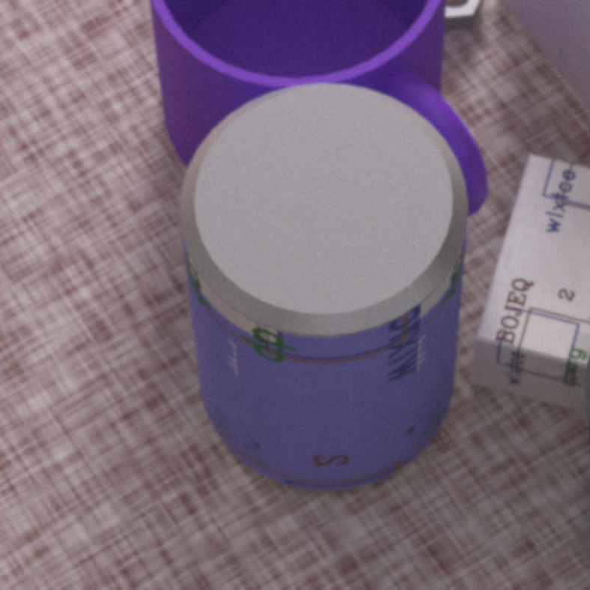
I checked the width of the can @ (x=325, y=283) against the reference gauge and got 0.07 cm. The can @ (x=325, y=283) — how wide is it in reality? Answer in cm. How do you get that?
0.07 cm can't be right, so I'll go by the picture.
Depth ≈ 68.0 cm
Edge pixels: (190, 302), (463, 271)
Apparent size = √((463 − 190)² + (302 − 271)²) = 275 px
Focal length ≈ 2610 px
Actual size = depth × apparent size ÷ focal length = 68.0 × 275 ÷ 2610 = 7.2 cm
